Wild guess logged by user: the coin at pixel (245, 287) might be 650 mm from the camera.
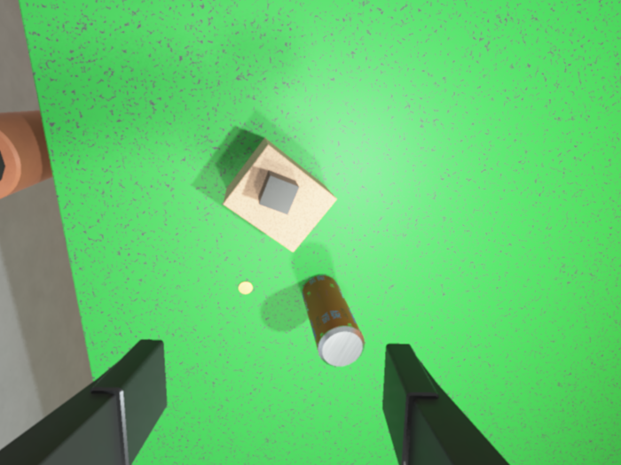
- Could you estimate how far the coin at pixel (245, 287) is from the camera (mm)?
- Its depth is about 511 mm.
